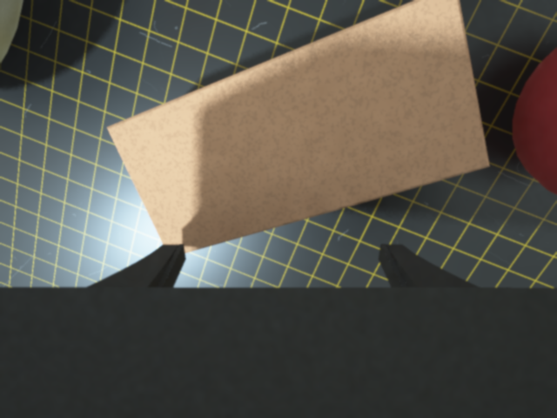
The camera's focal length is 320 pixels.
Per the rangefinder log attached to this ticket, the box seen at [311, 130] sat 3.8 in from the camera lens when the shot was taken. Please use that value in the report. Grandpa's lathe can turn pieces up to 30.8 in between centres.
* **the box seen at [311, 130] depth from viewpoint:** 3.8 in.
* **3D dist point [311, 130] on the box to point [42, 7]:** 4.9 in.
